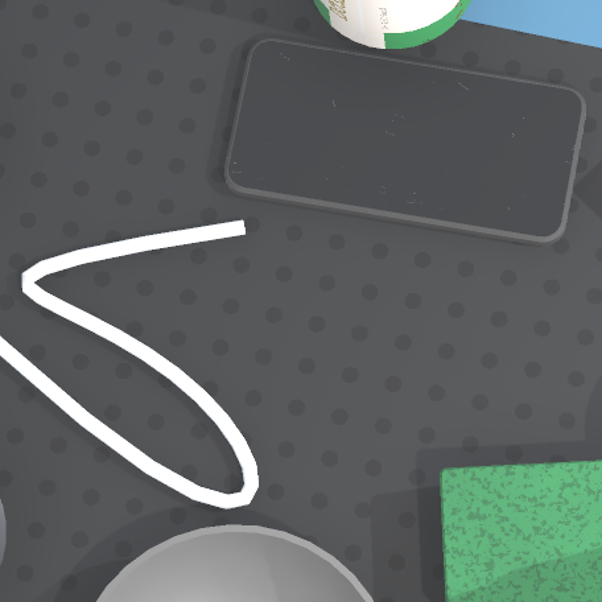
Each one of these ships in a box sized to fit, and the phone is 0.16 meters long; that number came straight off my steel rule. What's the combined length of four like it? 0.64 meters
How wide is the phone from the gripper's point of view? 0.08 meters
